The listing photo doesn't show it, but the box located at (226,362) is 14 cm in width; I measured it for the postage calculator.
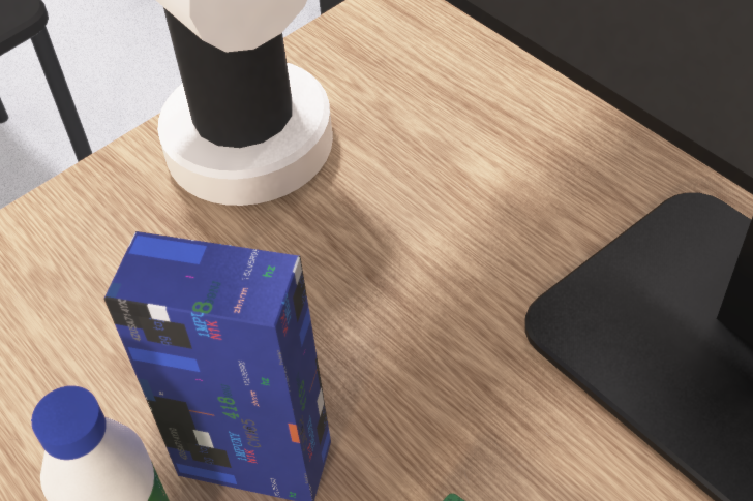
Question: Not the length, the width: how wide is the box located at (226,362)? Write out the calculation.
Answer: True span = 14.0 cm (as stated)
So the width is 14.0 cm.
